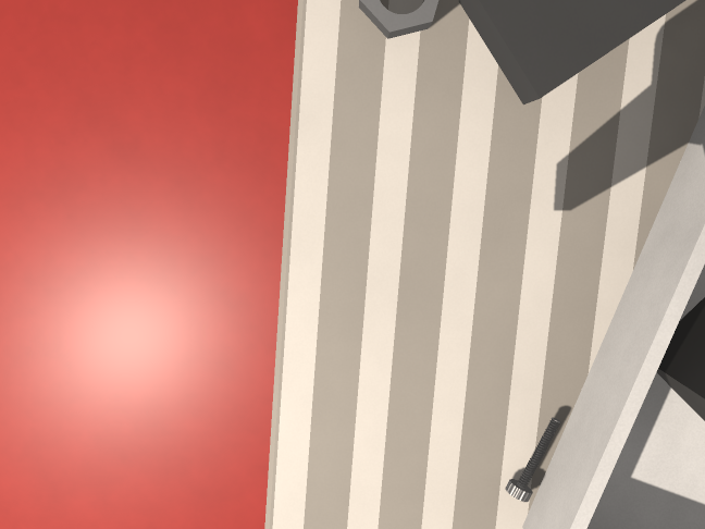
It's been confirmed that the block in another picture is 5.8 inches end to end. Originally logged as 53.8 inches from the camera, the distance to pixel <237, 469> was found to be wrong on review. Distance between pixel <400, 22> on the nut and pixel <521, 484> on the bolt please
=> I get 6.8 inches.
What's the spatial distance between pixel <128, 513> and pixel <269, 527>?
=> It's about 37 inches.
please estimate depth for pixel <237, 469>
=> Looks like 44.1 inches.
